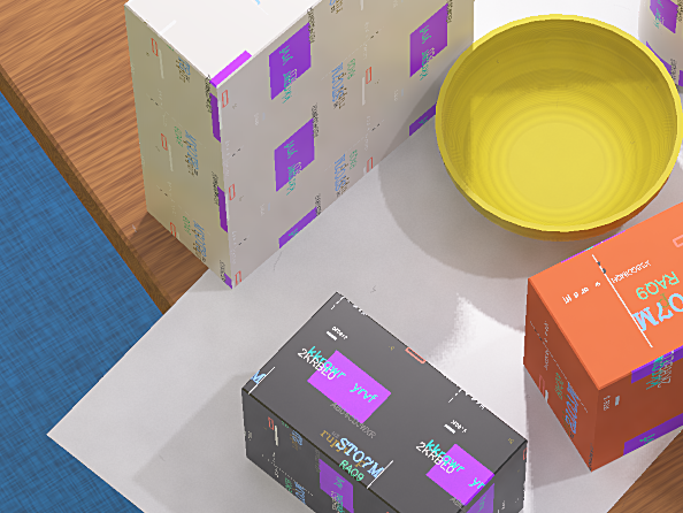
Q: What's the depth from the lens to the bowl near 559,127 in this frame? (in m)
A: It's roughly 2.19m from the lens.
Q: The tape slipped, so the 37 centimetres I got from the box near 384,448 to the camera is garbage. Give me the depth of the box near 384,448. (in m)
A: About 2.03m from the camera.
